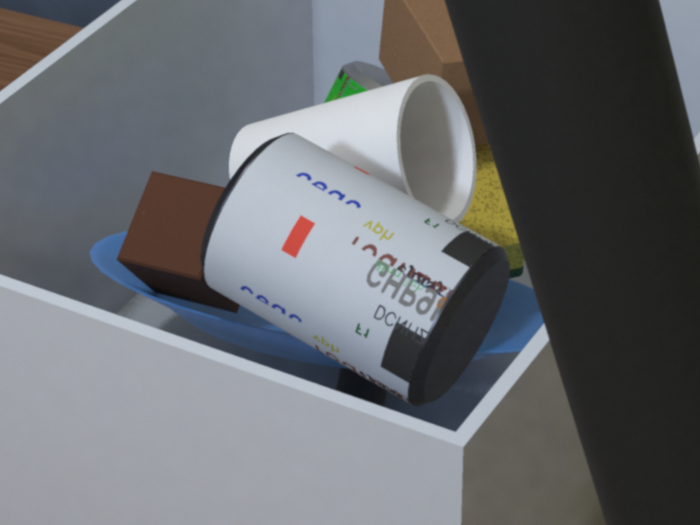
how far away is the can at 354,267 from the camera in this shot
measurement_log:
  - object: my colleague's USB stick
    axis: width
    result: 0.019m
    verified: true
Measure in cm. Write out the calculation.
Physical size ≈ 7.3 cm
Edges: (307, 344), (397, 190)
Size in the image = √((397 − 307)² + (344 − 190)²) = 178 px
Focal length ≈ 2290 px
Depth = focal length × physical size / size in the image = 2290 × 7.3 / 178 = 93.9 cm
